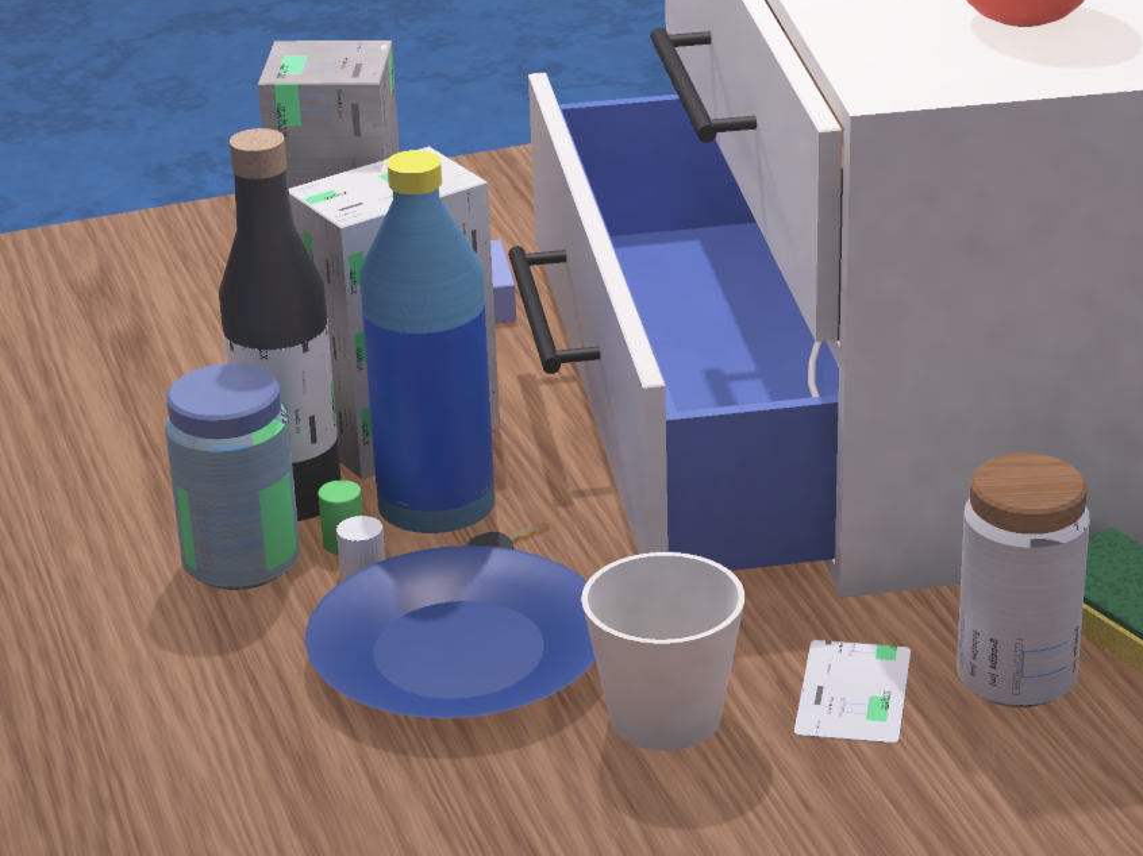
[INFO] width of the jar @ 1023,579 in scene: 0.06 m.
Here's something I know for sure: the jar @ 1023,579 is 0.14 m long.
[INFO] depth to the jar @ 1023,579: 1.44 m.
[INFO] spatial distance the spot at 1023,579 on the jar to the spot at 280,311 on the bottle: 0.47 m.
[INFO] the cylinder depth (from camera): 1.62 m.
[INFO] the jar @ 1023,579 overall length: 0.14 m.
